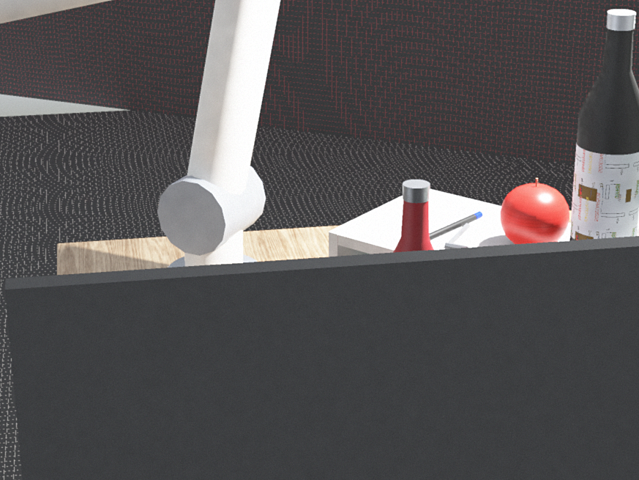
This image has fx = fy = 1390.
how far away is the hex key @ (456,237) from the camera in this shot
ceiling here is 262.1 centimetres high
171.2 centimetres
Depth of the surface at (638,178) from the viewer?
157.5 centimetres
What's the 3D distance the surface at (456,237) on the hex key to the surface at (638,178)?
24.4 centimetres
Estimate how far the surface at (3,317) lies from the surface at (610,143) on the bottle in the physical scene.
287.5 centimetres
